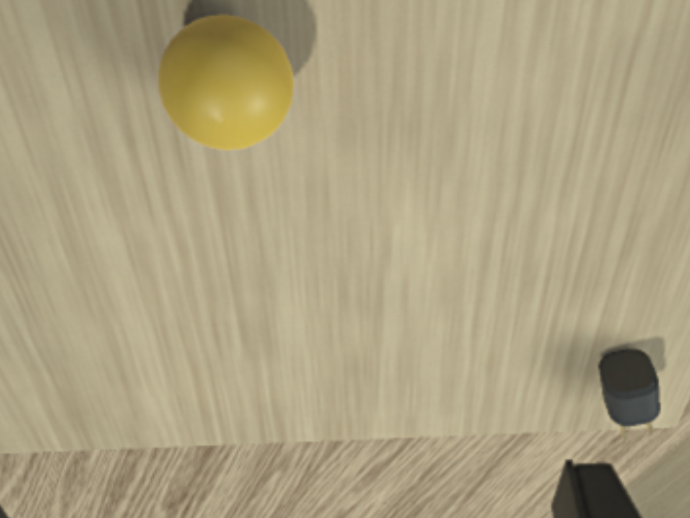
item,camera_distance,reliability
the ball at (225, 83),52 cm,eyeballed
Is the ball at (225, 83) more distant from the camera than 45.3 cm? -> No
